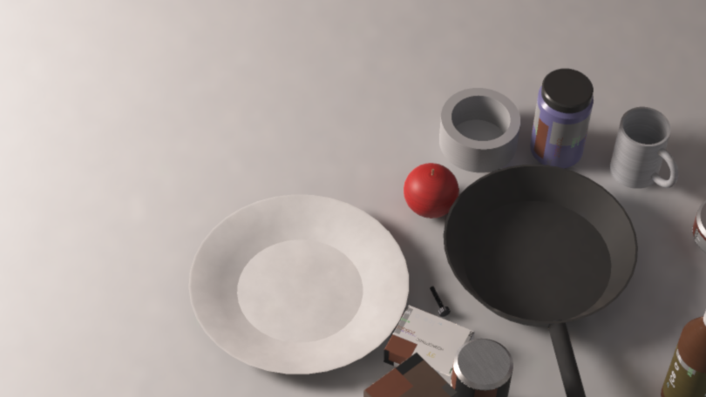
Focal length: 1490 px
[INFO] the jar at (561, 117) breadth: 0.07m
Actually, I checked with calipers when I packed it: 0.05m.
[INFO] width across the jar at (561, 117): 0.05m
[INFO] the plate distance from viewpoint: 1.33m
